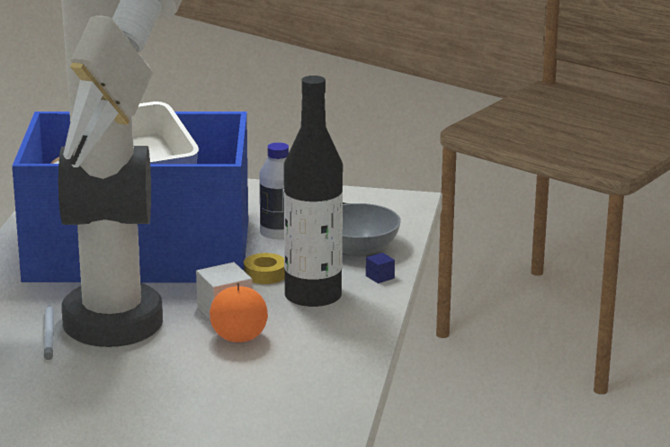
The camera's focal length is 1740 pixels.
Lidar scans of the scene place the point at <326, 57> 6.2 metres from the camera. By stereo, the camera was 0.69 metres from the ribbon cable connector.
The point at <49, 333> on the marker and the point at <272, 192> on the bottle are 0.48 metres apart.
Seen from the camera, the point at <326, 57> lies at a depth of 6.2 metres.
